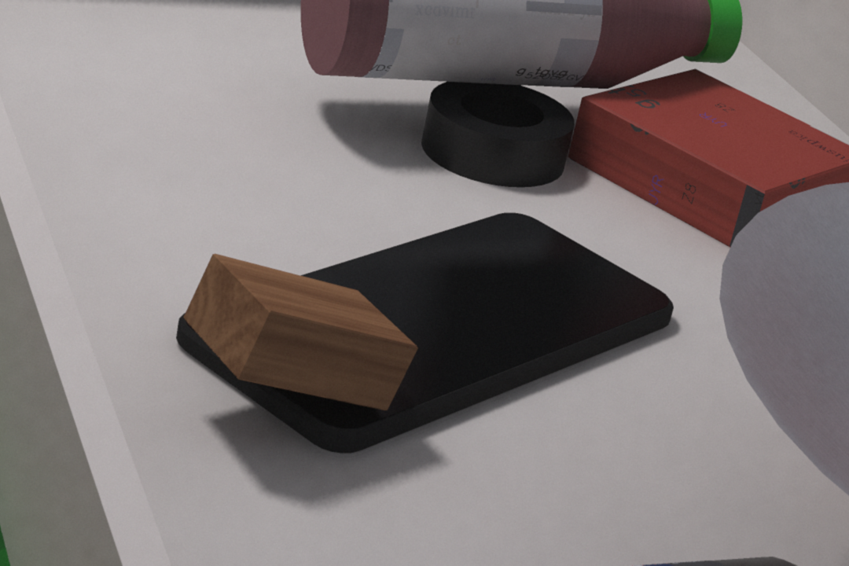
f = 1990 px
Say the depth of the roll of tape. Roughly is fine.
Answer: 73 cm.
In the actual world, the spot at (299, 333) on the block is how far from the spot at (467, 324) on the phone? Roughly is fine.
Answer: 10 cm.
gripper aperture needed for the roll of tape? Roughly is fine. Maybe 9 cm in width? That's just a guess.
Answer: 5 cm.
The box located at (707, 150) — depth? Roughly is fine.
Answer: 73 cm.
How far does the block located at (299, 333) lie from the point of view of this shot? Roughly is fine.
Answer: 53 cm.
